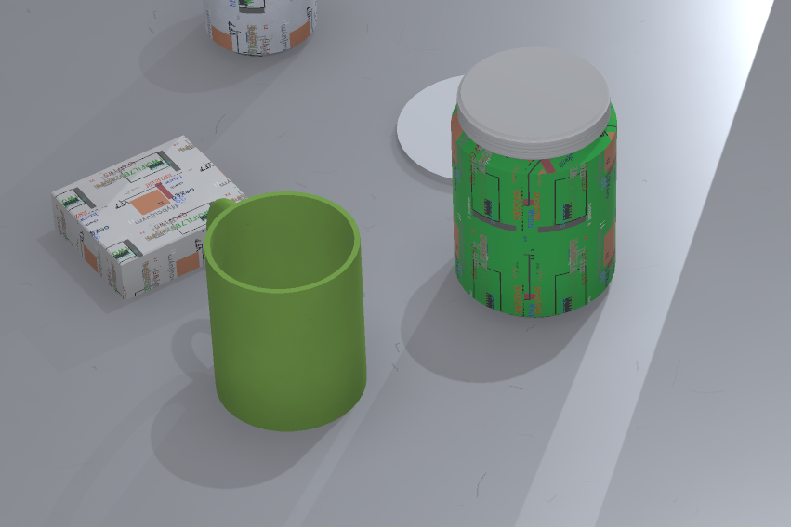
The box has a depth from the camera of 199 cm.
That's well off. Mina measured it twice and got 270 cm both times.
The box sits 270 cm from the camera.
